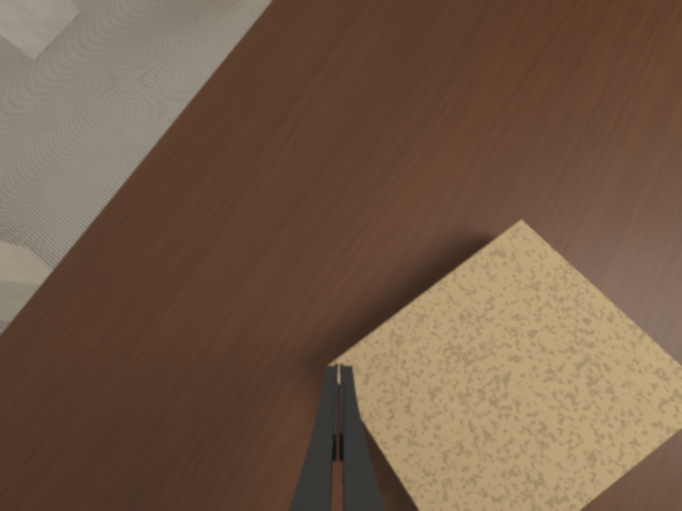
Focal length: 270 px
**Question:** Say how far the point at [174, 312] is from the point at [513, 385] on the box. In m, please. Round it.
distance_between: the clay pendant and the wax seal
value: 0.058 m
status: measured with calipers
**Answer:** Approx. 0.26 m.

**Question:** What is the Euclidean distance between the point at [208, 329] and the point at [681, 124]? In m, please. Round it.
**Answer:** Approx. 0.41 m.

